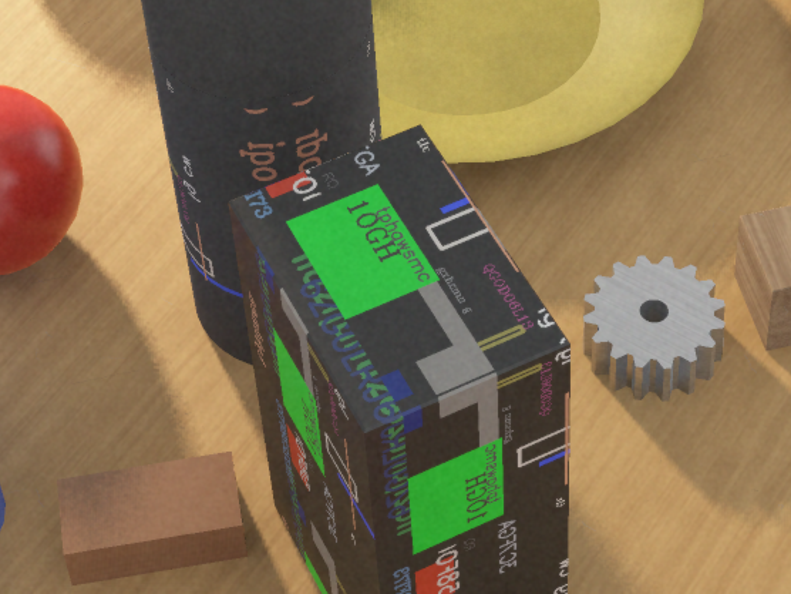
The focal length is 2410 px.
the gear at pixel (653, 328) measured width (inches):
2
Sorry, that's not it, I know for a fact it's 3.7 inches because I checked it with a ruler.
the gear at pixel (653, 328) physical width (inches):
3.7
